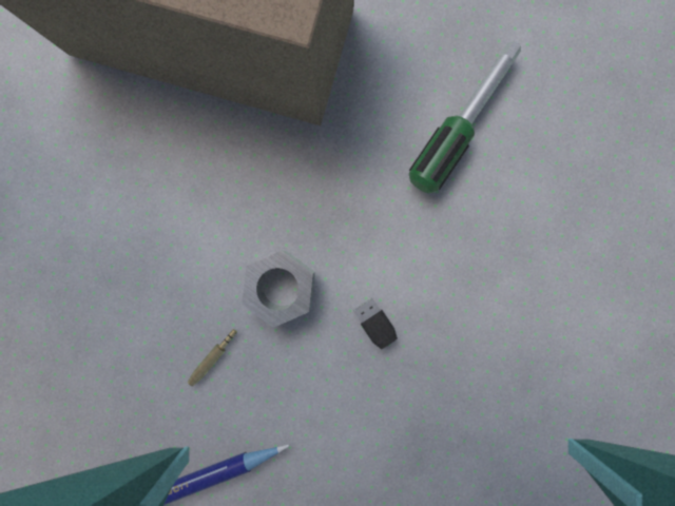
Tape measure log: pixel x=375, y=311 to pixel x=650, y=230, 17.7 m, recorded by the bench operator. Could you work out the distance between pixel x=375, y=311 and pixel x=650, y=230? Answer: Roughly 17.7 cm. The 17.7 m figure must have the wrong number or unit.
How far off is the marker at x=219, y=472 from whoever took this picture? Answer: 23.7 cm
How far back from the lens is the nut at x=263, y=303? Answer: 23.1 cm
